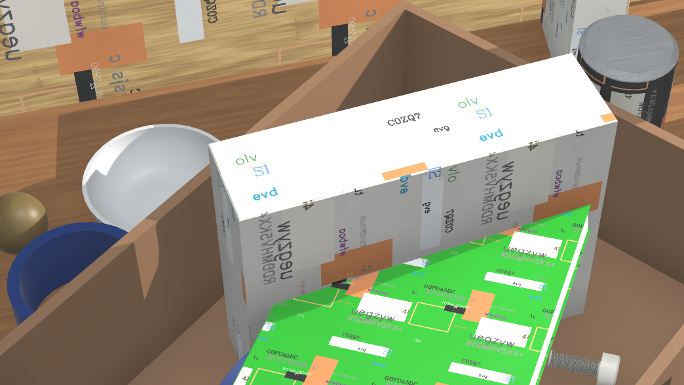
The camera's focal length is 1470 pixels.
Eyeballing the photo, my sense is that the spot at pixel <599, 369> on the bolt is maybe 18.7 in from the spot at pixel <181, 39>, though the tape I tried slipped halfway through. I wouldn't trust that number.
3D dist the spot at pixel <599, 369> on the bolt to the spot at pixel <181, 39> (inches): 25.1
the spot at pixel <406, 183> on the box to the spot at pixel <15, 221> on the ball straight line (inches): 12.1
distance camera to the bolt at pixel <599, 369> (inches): 36.4
